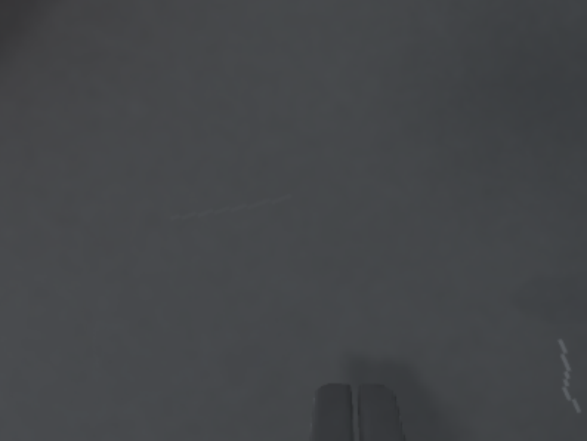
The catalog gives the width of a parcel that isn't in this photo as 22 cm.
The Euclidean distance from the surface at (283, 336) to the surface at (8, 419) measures 6.7 cm.
